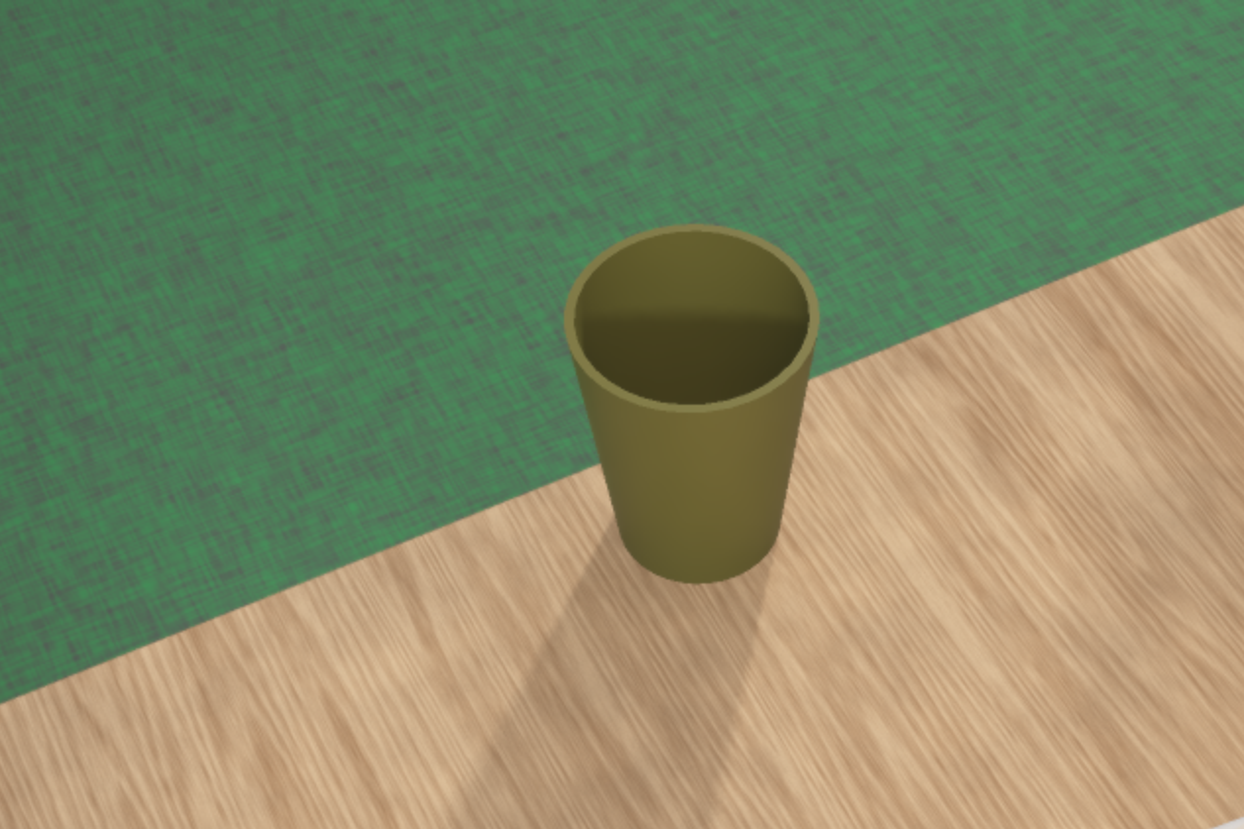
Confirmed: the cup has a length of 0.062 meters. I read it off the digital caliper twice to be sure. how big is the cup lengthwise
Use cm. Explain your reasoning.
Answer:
Physical span = 6.2 cm (given)
Answer: 6.2 cm
